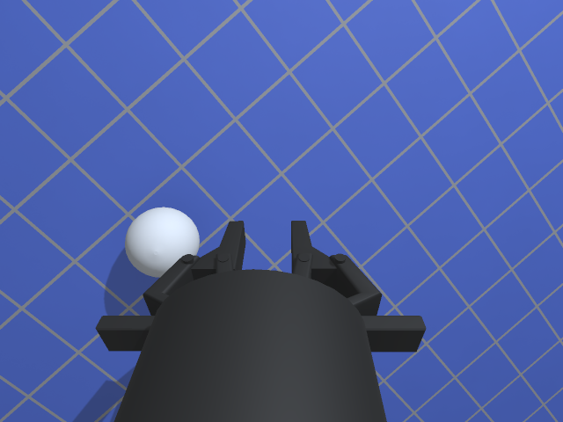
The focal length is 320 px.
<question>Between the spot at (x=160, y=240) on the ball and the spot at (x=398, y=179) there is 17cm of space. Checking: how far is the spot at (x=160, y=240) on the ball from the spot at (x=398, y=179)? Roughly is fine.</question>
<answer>17cm.</answer>
